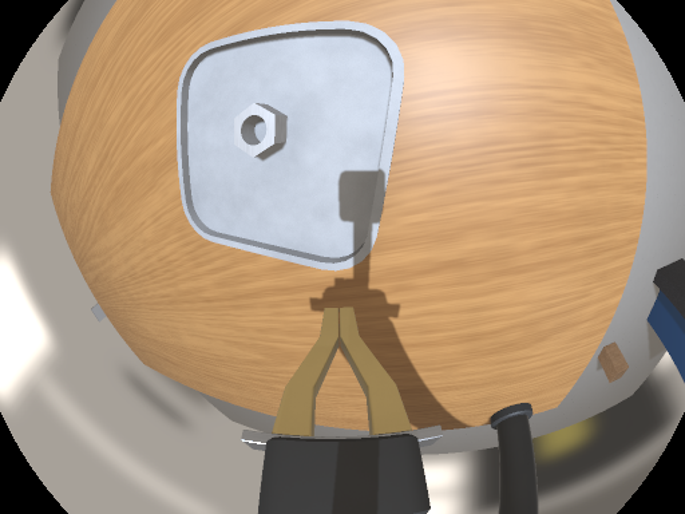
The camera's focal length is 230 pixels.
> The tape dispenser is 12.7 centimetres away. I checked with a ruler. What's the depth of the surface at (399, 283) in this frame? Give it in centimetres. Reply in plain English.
It's about 21.6 cm away.
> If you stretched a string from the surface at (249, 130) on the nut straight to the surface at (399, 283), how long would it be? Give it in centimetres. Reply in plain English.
Straight line: 19.1 cm.
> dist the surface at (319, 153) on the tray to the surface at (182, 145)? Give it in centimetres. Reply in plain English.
15.1 cm
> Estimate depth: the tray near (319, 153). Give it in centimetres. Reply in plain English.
17.1 cm.
